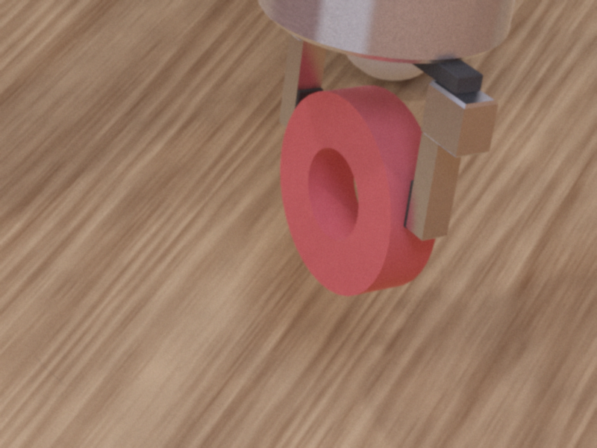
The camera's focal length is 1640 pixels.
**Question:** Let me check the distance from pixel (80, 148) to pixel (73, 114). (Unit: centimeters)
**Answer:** 2.5 centimeters

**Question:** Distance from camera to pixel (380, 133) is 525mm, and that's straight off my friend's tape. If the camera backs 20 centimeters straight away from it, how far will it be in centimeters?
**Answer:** 72.5 centimeters

